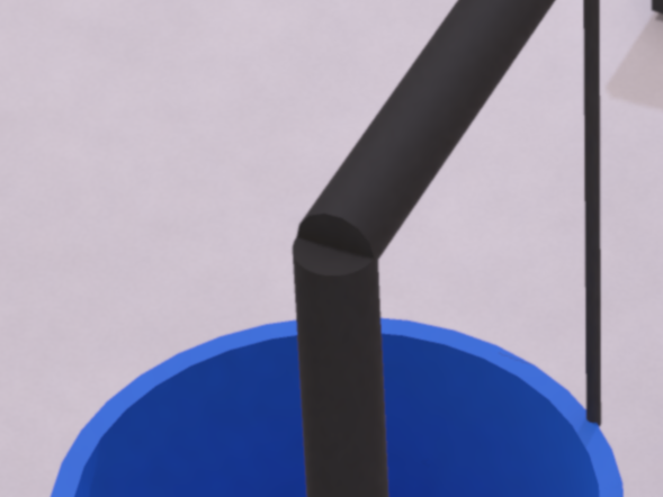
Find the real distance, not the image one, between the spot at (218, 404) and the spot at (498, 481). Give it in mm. About 38 mm
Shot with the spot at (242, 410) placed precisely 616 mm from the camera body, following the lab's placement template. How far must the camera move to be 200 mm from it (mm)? 416 mm
